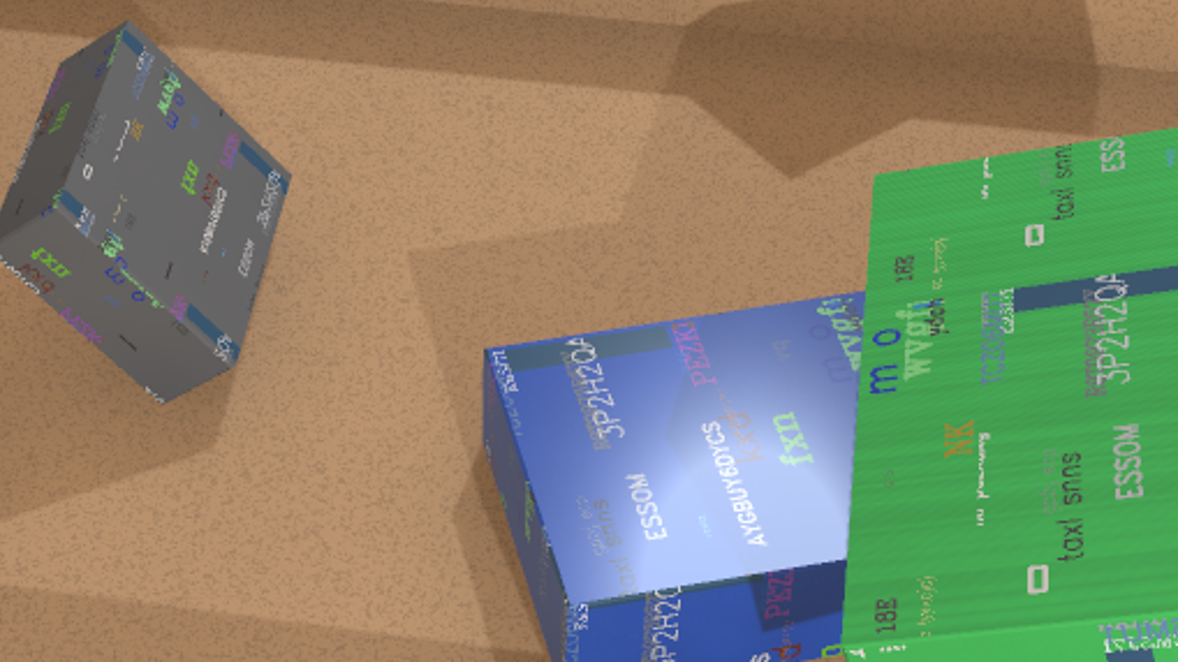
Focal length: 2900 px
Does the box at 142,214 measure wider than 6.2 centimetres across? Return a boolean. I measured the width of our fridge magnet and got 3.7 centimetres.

true

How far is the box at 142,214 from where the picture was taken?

Maybe 79.2 centimetres.

